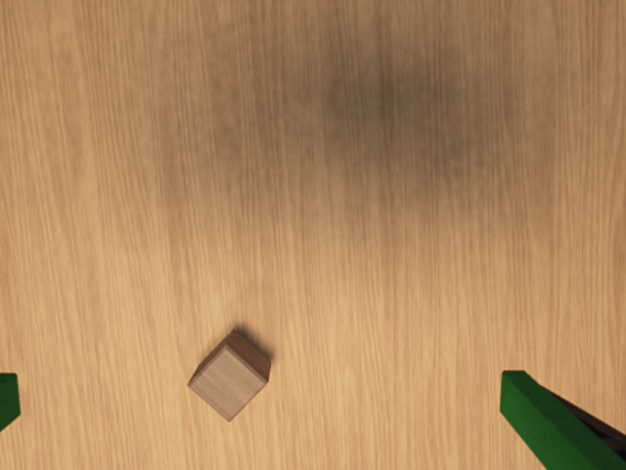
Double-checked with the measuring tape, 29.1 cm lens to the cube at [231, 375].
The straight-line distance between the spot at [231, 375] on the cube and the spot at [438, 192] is 18.8 cm.
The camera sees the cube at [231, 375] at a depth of 29.1 cm.
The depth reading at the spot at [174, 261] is 32 cm.
